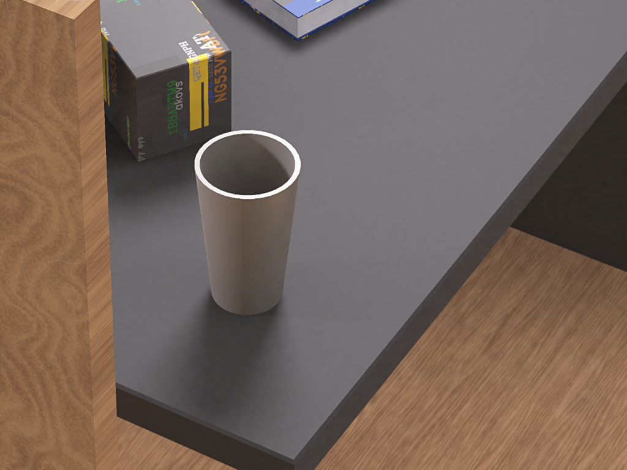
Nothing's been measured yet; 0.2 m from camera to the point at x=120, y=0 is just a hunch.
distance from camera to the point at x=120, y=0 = 1.9 m.
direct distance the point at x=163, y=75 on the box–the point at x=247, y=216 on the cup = 0.2 m.
